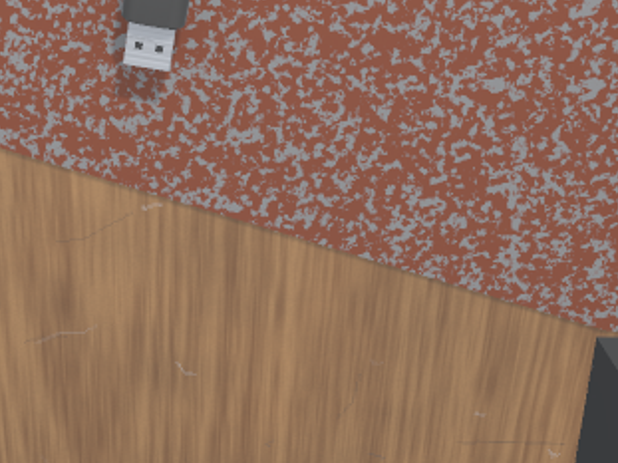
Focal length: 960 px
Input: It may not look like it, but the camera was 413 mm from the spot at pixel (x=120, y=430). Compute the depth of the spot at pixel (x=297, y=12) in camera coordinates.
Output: That's 328 mm.
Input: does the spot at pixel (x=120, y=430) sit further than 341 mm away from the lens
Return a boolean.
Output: True
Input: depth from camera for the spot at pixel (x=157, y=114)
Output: Depth: 342 mm.
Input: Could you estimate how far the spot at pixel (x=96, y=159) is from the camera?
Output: Depth: 349 mm.
